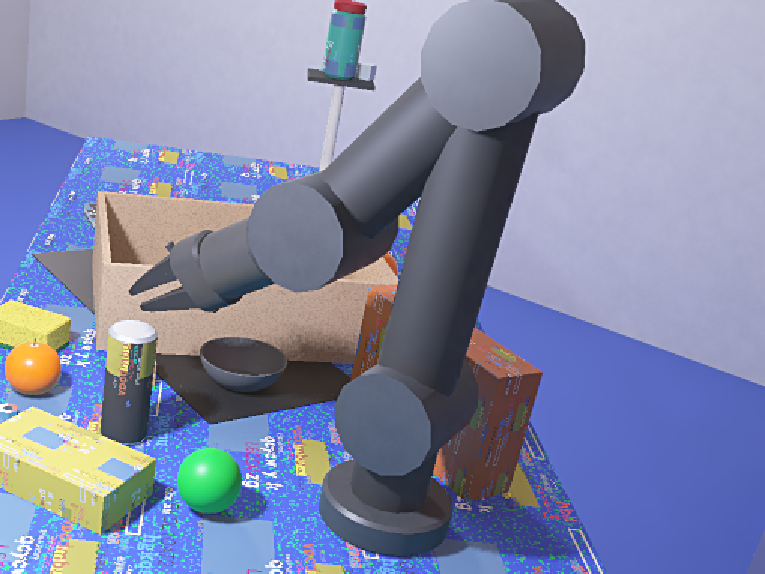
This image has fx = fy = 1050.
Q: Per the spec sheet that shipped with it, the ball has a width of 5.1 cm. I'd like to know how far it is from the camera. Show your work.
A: Real span ≈ 5.1 cm, as given
Endpoints: (178, 480), (241, 480)
Span in pixels = 241 - 178 = 63 px
Distance = focal length × real span / span in pixels = 1050 × 5.1 / 63 = 85.0 cm
